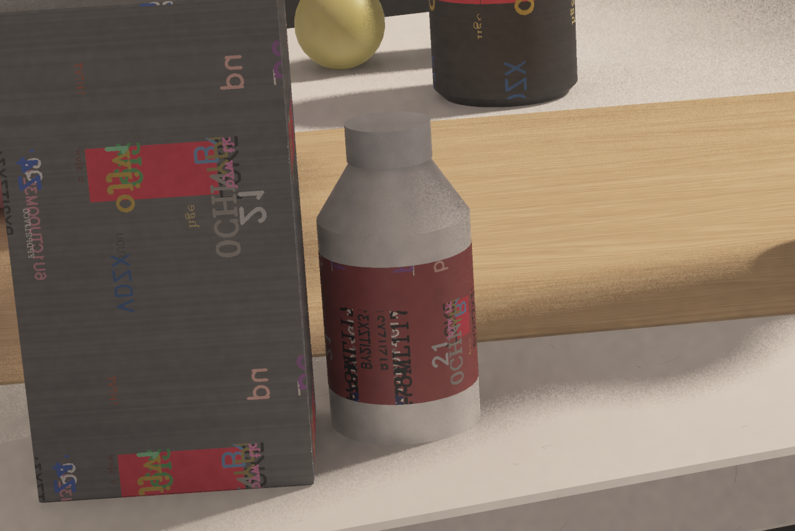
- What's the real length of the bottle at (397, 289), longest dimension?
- Approximately 4.6 inches
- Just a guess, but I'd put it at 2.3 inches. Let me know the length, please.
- Approximately 4.6 inches
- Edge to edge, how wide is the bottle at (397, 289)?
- Approximately 2.1 inches
